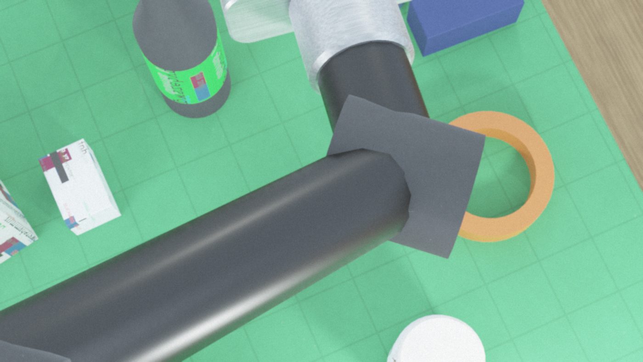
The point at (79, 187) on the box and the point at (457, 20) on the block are 0.336 m apart.
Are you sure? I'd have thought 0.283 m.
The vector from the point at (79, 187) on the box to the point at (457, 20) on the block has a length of 0.336 m.
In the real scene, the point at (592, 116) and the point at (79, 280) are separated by 0.587 m, point to point.
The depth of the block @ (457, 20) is 0.875 m.
